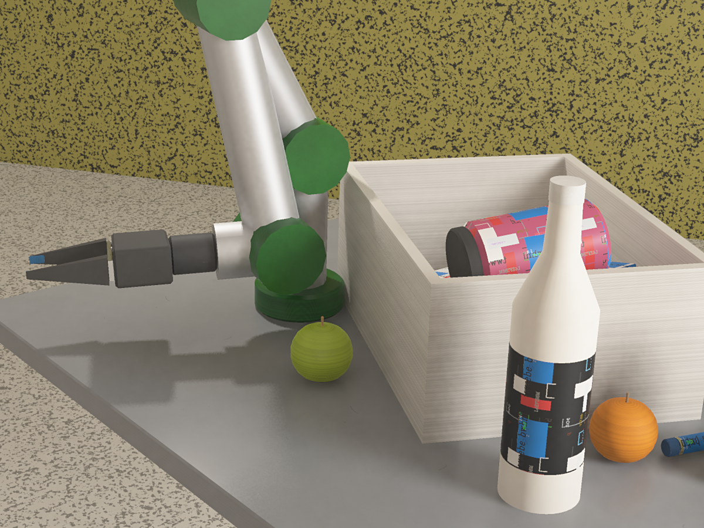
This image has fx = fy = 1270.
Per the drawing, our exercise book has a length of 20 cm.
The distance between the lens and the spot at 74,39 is 419.7 cm.
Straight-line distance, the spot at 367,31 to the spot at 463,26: 30 cm.
